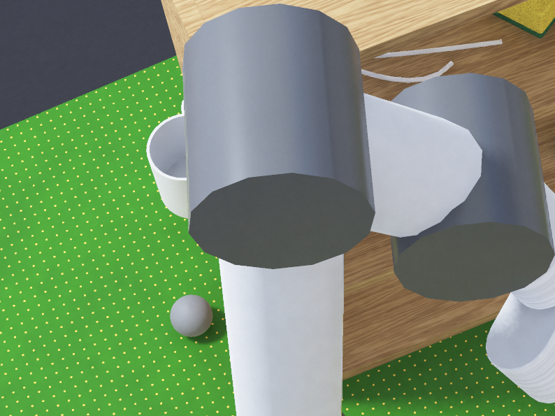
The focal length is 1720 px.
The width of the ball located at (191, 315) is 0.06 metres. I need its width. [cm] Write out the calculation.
Actual size: about 6.0 cm (given)
So the width is 6.0 cm.
